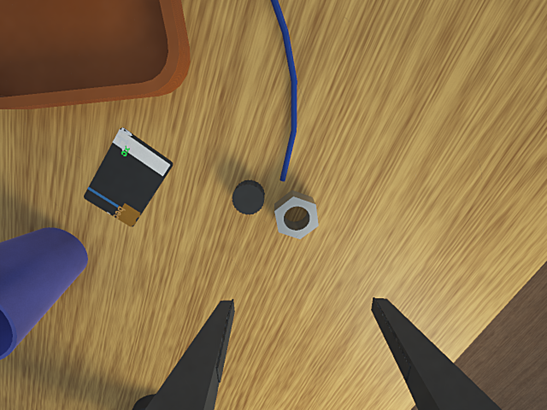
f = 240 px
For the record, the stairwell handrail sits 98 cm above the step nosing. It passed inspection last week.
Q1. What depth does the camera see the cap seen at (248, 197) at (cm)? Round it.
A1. 22 cm.

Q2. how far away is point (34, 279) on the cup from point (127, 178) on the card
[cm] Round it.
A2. 11 cm.

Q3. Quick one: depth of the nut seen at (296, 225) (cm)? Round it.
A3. 24 cm.

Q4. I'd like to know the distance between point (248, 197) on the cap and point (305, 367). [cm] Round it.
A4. 26 cm.

